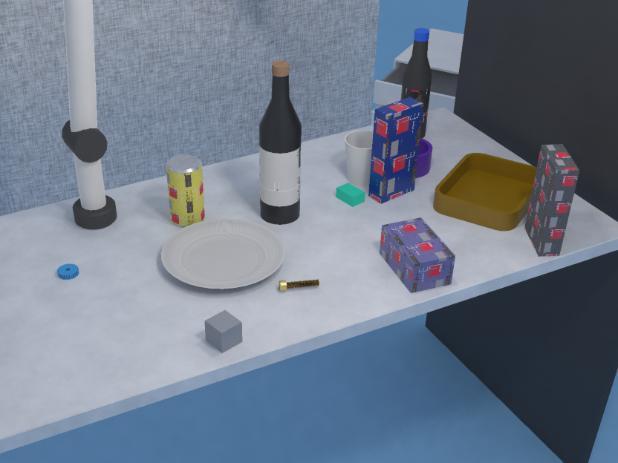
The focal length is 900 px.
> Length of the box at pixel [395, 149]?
0.19m
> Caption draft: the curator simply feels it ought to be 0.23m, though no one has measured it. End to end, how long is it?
0.19m
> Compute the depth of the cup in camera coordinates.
1.76m
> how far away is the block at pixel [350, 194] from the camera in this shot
1.74m
